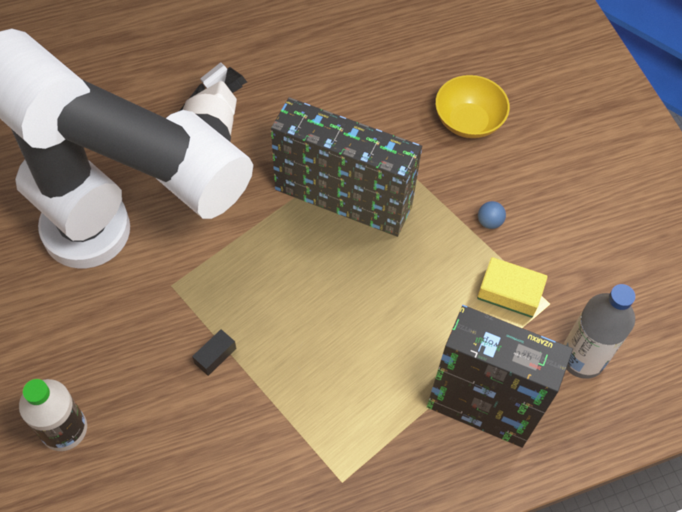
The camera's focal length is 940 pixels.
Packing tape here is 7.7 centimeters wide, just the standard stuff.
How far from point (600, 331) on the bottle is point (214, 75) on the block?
68.3 centimeters
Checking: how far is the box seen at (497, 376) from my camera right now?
113.2 centimeters
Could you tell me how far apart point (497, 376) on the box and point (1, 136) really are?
90.2 centimeters
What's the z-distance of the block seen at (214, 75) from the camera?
143.3 centimeters
